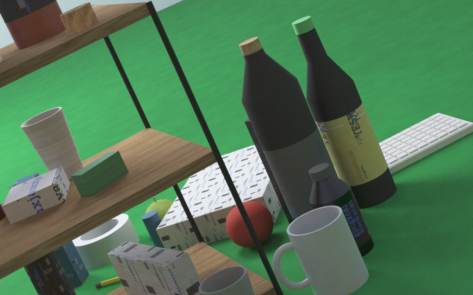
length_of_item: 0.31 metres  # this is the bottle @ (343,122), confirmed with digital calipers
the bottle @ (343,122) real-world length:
0.31 metres.
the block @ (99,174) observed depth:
1.39 metres.
